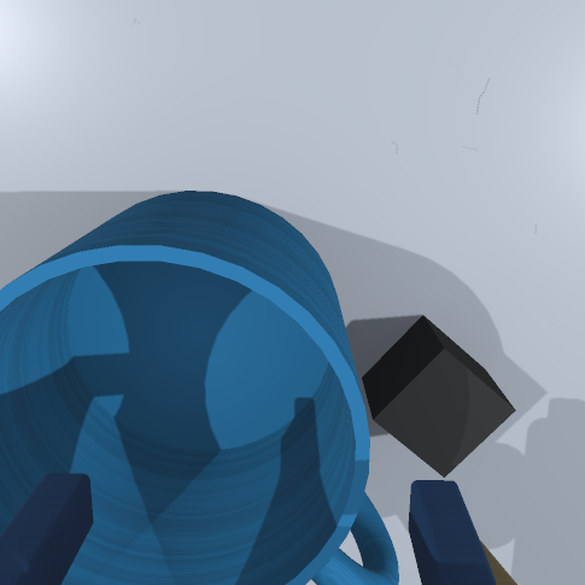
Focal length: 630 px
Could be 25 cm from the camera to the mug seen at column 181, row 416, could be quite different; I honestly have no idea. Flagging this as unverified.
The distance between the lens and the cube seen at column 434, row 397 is 18 cm.
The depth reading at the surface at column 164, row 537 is 17 cm.
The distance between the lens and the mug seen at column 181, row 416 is 21 cm.
